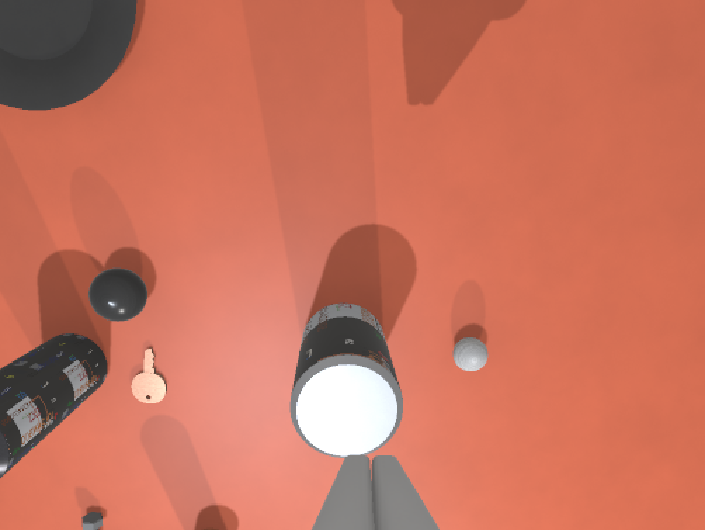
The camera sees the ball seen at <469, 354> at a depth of 38 cm.
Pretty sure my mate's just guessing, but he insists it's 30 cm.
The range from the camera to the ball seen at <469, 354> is 38 cm.
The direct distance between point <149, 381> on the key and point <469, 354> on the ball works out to 26 cm.
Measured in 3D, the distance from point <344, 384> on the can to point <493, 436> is 21 cm.
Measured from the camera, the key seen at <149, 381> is 39 cm away.
